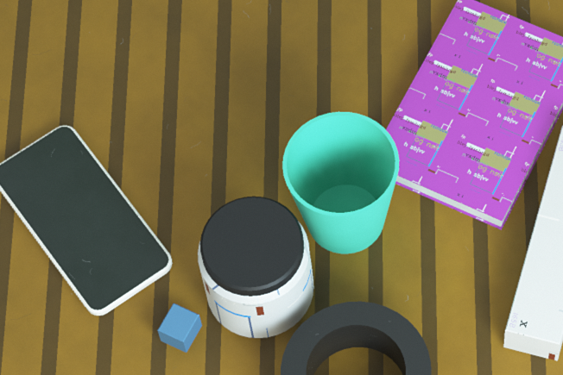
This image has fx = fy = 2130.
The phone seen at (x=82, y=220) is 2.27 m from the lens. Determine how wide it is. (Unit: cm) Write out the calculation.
Depth = 227.0 cm (from the question)
Endpoints: (42, 247), (120, 190)
Apparent size = √((120 − 42)² + (247 − 190)²) = 97 px
True size = depth × apparent size ÷ focal length = 227.0 × 97 ÷ 2130 = 10.3 cm
